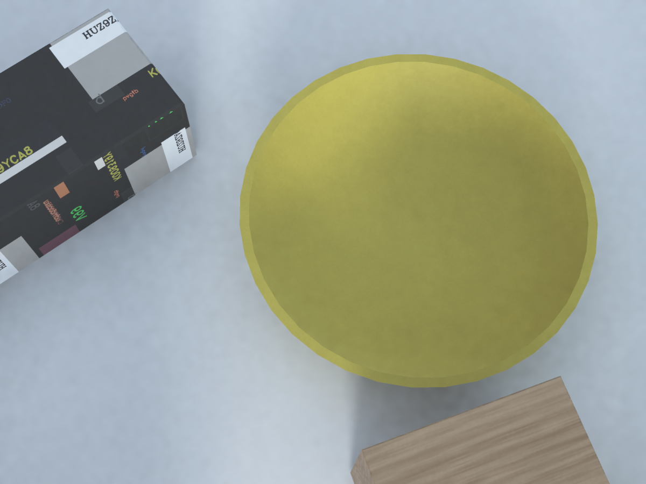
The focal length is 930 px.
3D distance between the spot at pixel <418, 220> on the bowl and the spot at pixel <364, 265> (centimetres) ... 2.5
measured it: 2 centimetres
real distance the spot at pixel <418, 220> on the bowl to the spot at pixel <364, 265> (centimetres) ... 2
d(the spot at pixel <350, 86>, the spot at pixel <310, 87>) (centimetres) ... 1.2
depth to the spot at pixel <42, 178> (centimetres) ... 22.8
